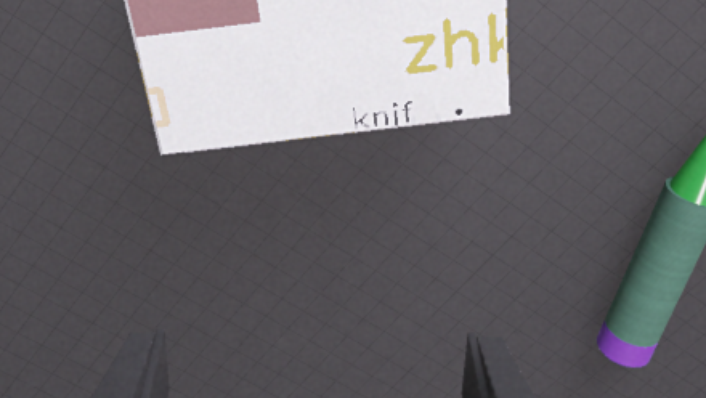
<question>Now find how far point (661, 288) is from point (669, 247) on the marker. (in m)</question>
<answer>about 0.013 m</answer>
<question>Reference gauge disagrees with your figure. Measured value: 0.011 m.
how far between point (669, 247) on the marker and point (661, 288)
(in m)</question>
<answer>0.011 m</answer>
